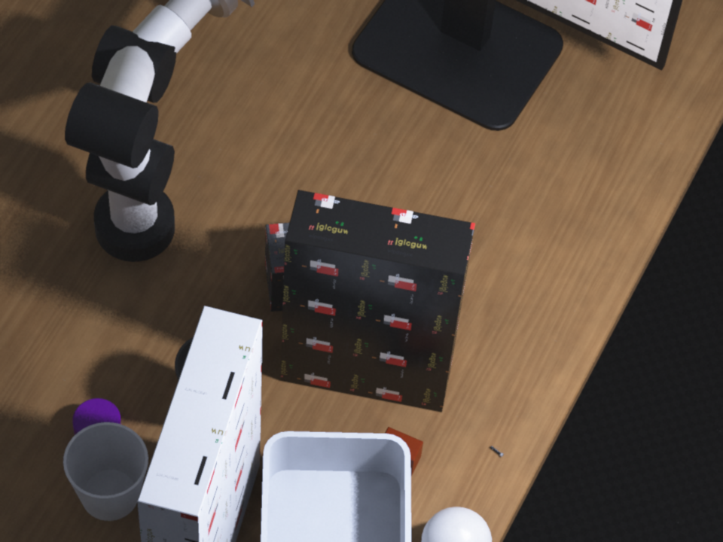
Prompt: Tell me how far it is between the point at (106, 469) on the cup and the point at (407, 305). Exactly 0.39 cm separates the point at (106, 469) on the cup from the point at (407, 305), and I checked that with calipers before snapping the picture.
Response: 0.39 cm can't be right. It looks like about 0.39 metres.

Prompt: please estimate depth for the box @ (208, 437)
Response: I'd estimate 2.1 metres.

